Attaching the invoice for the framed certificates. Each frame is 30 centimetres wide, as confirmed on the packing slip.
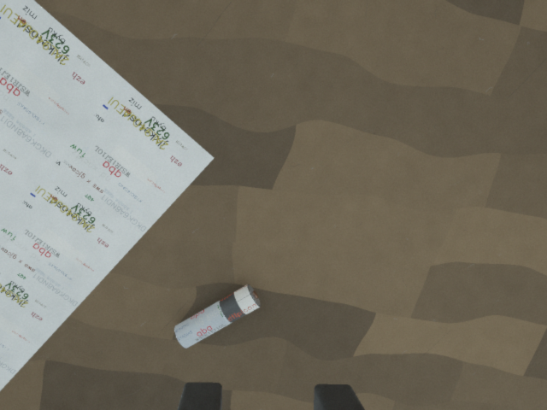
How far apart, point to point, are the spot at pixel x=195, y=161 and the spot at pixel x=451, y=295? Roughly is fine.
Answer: about 17 centimetres
